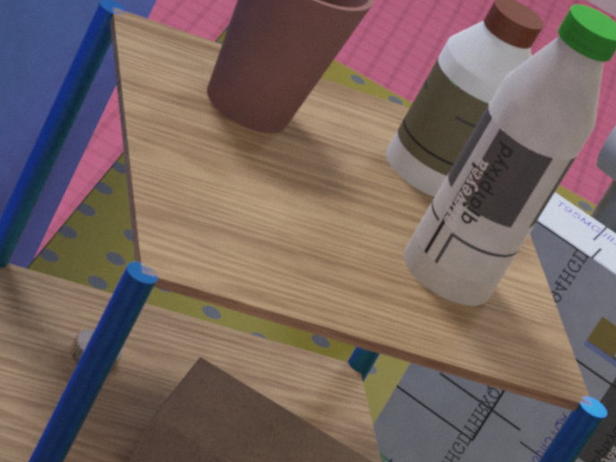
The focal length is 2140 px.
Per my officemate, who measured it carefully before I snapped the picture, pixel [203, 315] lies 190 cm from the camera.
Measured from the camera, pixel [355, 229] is 125 cm away.
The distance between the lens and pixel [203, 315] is 190 cm.
